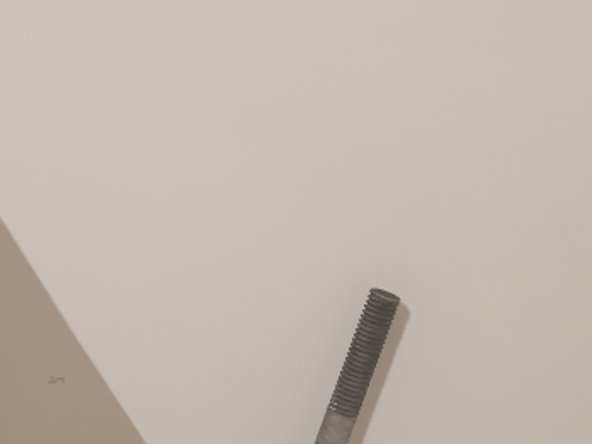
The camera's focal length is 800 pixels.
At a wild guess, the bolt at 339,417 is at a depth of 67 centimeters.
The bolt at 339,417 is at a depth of 15 centimeters.
